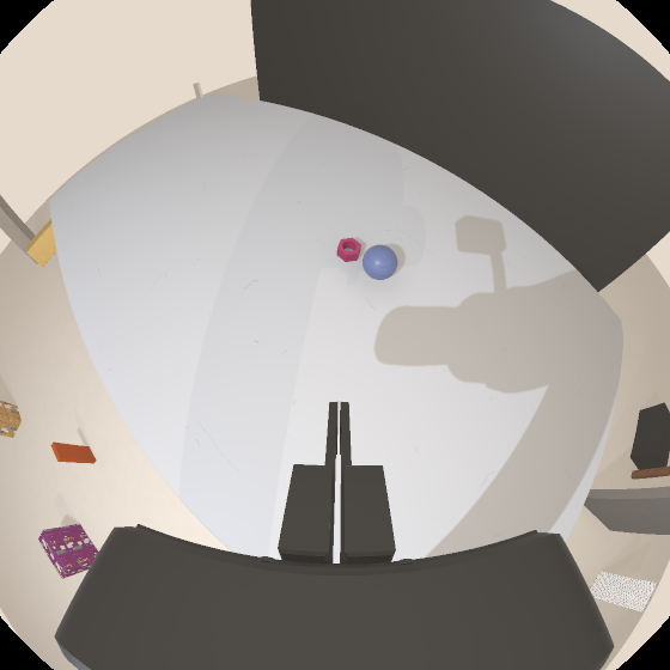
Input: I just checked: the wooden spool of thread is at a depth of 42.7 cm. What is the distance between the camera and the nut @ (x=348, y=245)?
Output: 32 cm
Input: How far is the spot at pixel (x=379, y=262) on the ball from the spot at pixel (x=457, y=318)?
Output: 11.3 cm
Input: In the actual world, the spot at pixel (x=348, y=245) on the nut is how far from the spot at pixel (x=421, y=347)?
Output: 14.9 cm
